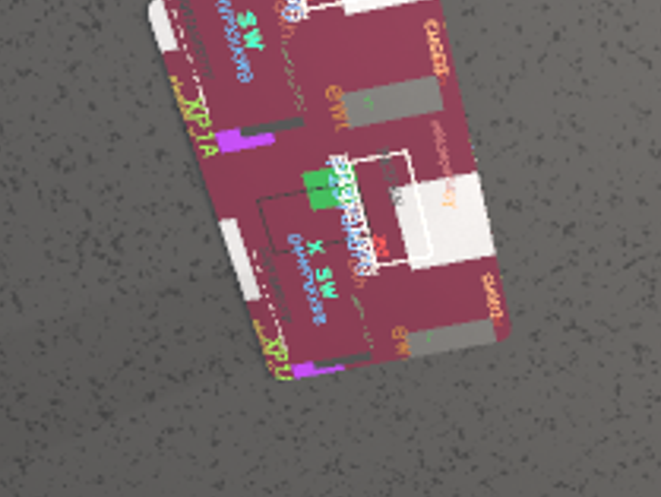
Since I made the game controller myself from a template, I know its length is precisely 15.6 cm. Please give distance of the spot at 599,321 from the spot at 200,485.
10.1 cm

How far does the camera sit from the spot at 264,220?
19.7 cm

